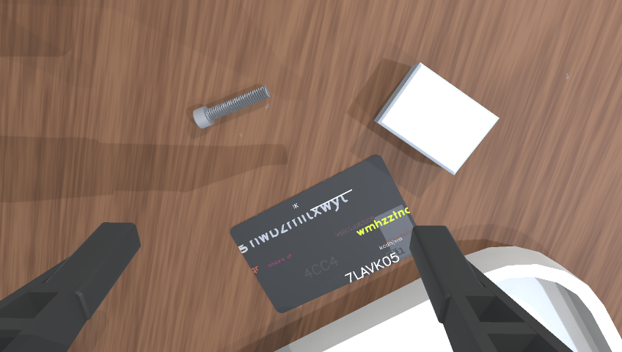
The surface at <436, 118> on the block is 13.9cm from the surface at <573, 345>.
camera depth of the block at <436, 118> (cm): 14.6
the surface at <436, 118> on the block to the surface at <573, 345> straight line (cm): 13.9
